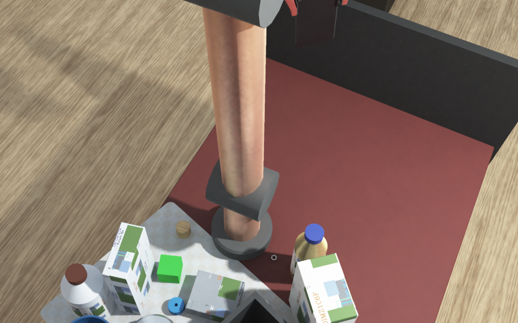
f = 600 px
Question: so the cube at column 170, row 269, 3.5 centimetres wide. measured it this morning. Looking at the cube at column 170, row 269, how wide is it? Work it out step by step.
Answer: Actual span ≈ 3.5 cm (your figure)
Answer: 3.5 cm
